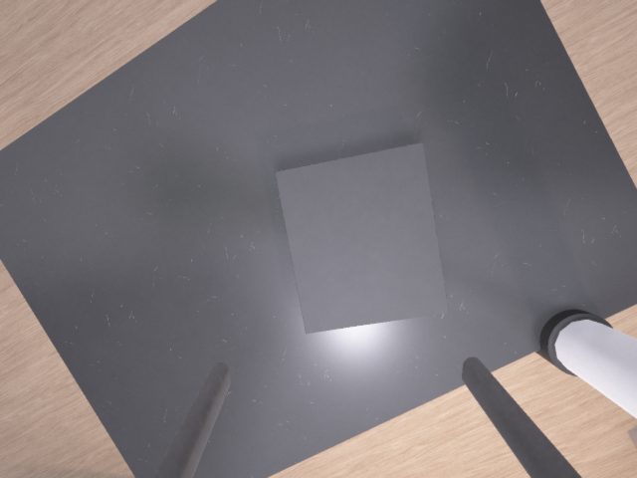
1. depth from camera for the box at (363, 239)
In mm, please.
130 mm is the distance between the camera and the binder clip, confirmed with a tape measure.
392 mm.
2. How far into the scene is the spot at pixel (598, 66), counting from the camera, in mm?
1221 mm.
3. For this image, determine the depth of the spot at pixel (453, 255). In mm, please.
416 mm.
